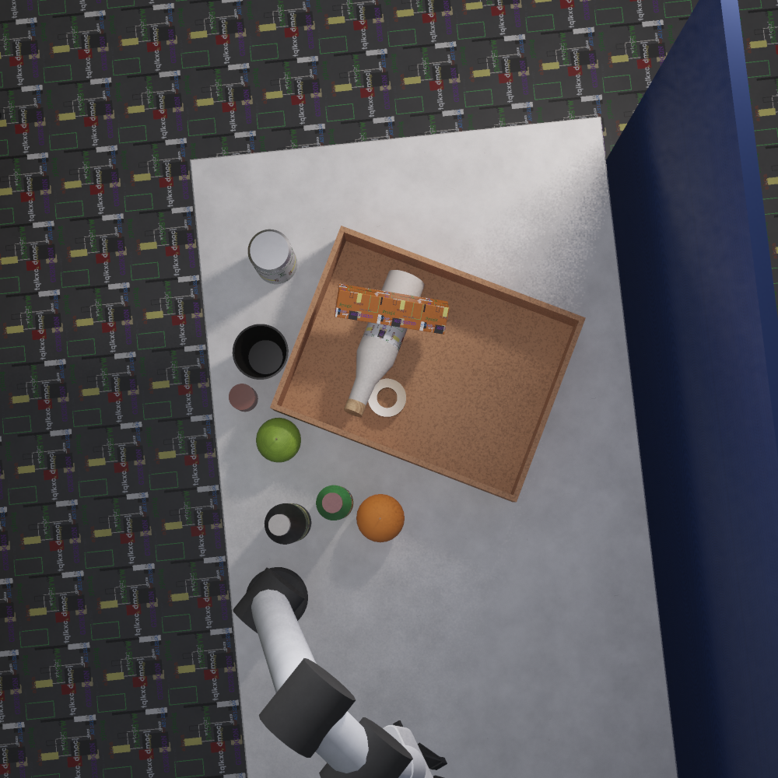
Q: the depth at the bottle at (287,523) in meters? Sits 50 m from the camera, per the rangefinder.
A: I think there's been a mix-up: it looks like 1.98 m, not 50 m.
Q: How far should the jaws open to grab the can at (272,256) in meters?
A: 0.06 m
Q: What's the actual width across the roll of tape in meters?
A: 0.05 m
